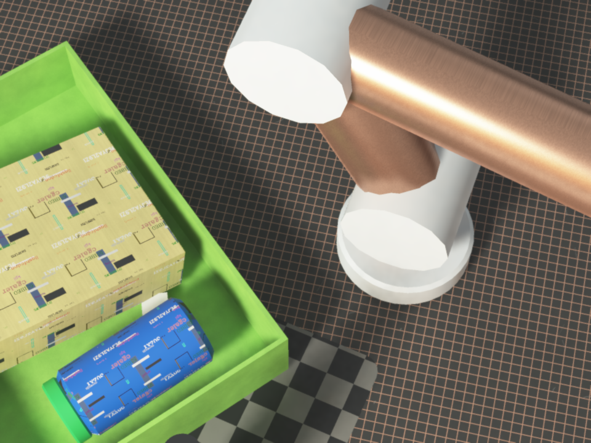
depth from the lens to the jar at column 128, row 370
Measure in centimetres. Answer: Approximately 110.8 centimetres
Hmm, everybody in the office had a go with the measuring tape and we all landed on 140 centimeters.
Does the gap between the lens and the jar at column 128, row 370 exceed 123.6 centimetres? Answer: Yes
